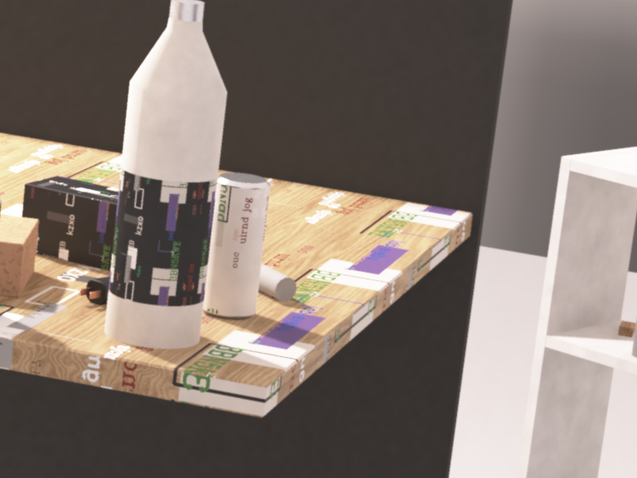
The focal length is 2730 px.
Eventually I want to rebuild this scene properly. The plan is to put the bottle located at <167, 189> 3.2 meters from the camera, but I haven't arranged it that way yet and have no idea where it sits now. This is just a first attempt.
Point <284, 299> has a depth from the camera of 2.7 meters.
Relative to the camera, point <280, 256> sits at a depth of 2.9 meters.
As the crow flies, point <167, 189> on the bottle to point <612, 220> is 1.7 meters.
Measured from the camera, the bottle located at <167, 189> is 2.4 meters away.
